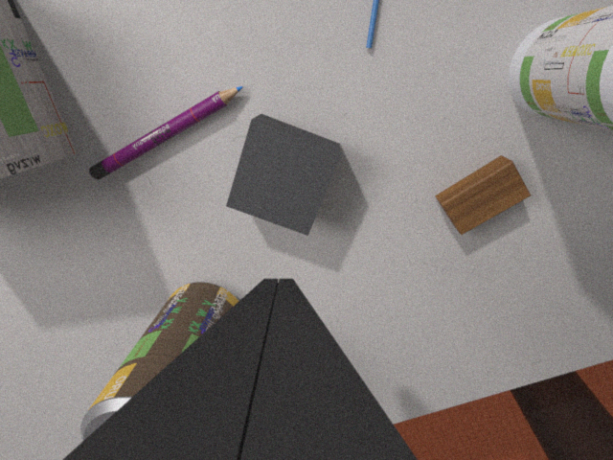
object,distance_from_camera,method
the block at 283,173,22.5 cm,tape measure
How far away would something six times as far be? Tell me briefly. That comes to 135 cm.
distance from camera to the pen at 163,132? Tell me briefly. The camera is 24.3 cm from the pen at 163,132.
